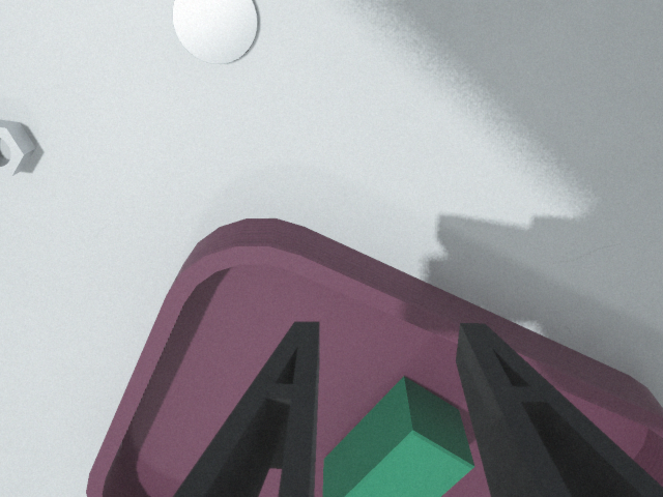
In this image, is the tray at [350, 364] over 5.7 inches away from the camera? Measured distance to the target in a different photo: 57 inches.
Yep
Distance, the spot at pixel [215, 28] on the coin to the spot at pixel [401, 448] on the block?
5.9 inches
